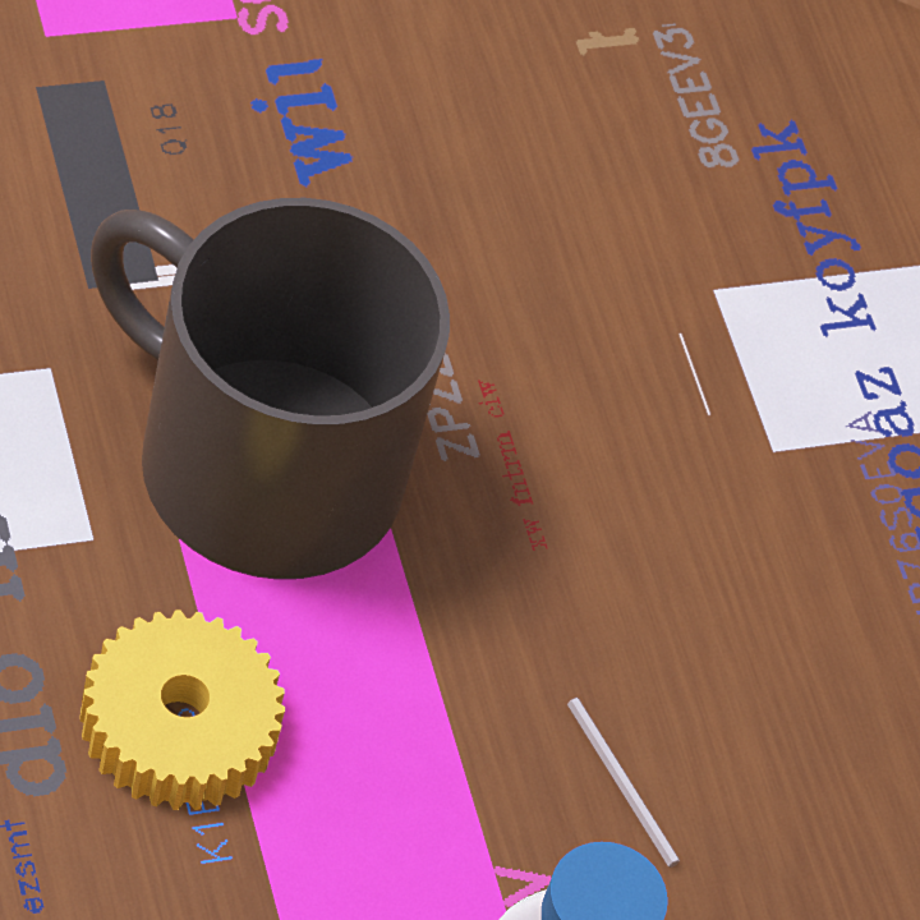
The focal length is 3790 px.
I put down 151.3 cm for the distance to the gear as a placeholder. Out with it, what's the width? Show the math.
Depth ≈ 111.1 cm
Edges: (83, 691), (280, 728)
Size in pixels = √((280 − 83)² + (728 − 691)²) = 200 px
Actual size = depth × size in pixels / focal length = 111.1 × 200 / 3790 = 5.9 cm
